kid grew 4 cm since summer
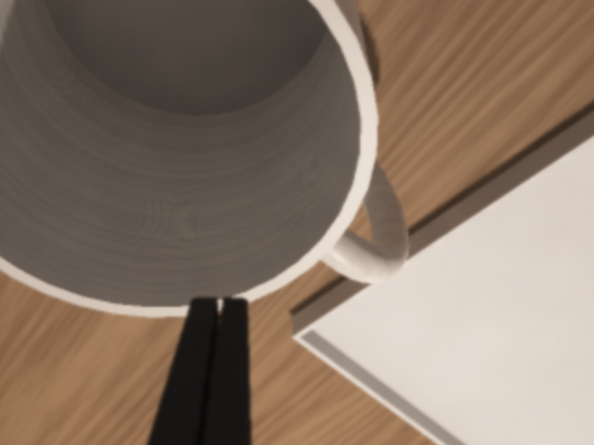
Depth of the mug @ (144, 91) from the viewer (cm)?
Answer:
22.4
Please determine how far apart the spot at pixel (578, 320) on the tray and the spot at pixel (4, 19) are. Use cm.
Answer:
23.3
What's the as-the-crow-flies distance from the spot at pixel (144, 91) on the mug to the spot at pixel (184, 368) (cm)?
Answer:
14.5
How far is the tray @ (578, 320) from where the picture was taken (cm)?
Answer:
28.8
